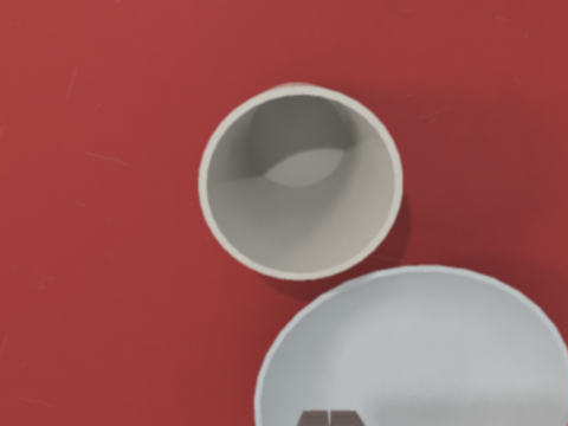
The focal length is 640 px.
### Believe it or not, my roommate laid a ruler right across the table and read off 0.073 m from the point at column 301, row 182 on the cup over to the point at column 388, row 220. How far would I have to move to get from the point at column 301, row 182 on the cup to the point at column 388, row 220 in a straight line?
0.073 m

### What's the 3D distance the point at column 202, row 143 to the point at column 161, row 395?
0.138 m

